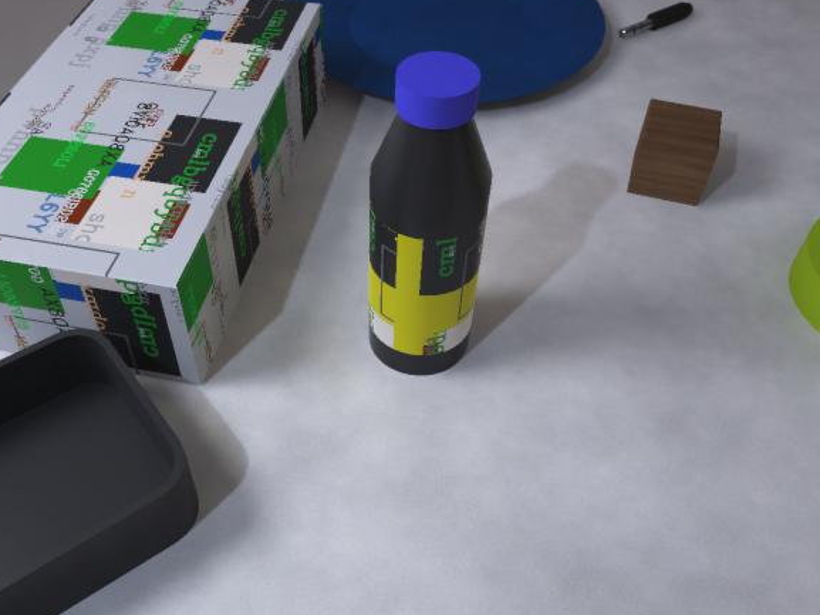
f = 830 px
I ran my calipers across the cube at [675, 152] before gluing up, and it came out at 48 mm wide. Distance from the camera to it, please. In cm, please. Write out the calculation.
Physical size: about 4.8 cm (as stated)
Opposite edges: (637, 144), (715, 160)
Apparent size = sqrt((715 - 637)^2 + (160 - 144)^2) = 80 px
Distance = focal length * physical size / apparent size = 830 * 4.8 / 80 = 49.8 cm
